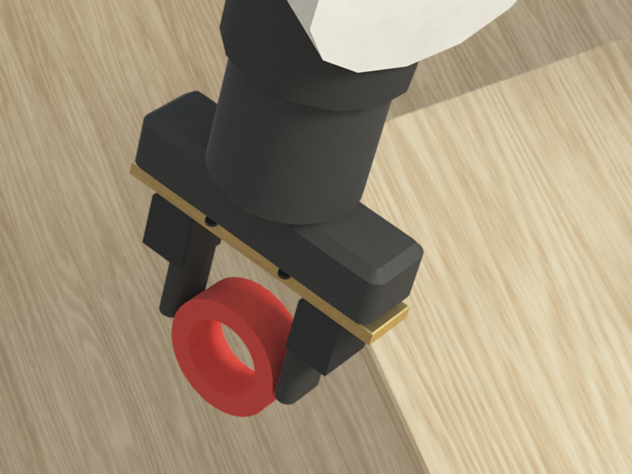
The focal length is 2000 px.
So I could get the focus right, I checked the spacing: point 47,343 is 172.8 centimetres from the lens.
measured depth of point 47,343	172.8 centimetres
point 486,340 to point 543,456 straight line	6.3 centimetres
